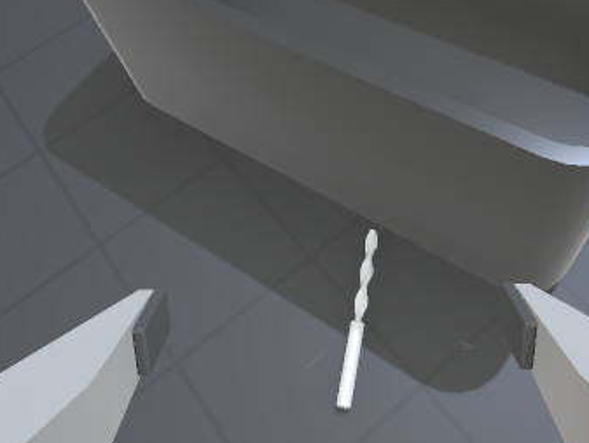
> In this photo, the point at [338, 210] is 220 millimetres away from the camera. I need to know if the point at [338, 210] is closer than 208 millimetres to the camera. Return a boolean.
false
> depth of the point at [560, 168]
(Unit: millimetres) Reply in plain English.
127 millimetres.
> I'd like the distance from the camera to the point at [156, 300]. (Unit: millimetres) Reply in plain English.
It's 110 millimetres away.
